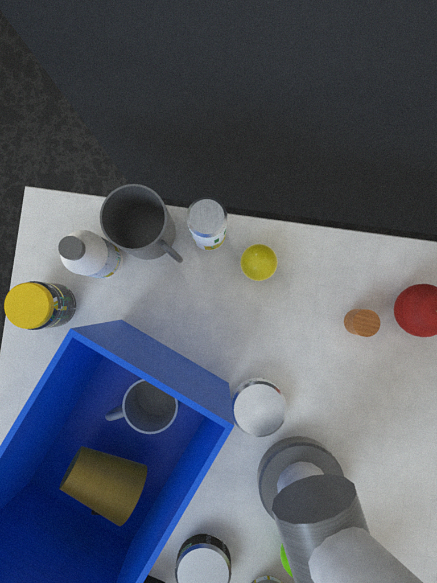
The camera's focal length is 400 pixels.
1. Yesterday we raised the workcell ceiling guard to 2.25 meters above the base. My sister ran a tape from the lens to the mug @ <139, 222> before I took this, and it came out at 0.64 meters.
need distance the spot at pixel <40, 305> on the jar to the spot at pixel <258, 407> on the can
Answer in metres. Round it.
0.35 meters
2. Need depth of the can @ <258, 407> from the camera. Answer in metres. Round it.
The camera is 0.6 meters from the can @ <258, 407>.
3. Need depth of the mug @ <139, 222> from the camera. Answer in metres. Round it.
From what you told me, 0.64 meters.
